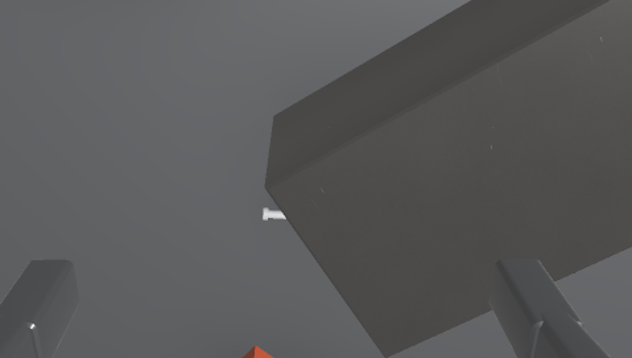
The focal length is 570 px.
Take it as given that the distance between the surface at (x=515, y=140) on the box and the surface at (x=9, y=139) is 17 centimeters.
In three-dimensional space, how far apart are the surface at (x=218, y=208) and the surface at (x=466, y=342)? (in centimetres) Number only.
11.7
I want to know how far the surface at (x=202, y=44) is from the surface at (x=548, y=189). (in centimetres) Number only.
11.5
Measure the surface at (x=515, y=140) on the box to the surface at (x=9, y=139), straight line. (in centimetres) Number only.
17
